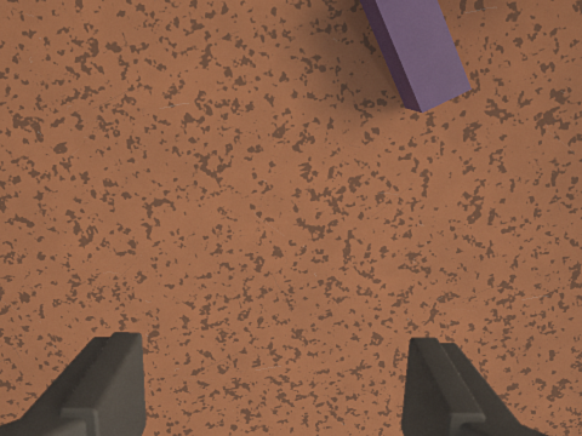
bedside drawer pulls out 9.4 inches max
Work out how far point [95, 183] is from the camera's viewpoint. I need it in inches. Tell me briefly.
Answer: About 15.8 inches from the camera.
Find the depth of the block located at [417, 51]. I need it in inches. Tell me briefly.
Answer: 12.6 inches from the camera.
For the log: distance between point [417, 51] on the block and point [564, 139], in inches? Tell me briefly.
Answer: Roughly 6.1 inches in a straight line.
